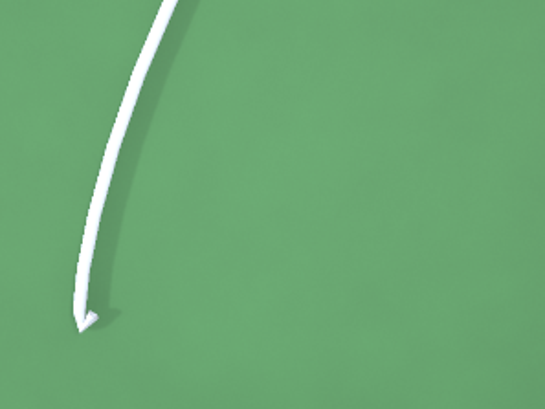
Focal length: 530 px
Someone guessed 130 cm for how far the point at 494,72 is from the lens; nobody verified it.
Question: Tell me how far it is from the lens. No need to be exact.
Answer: 15 cm

